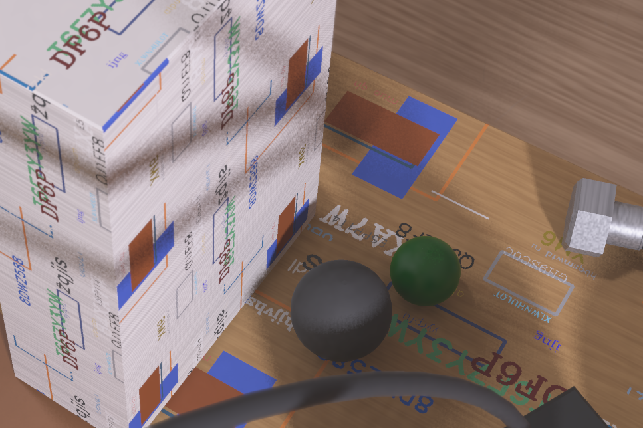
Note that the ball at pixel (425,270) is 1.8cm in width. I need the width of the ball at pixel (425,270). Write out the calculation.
True span ≈ 1.8 cm, as given
There's nothing to calculate: the width is 1.8 cm.
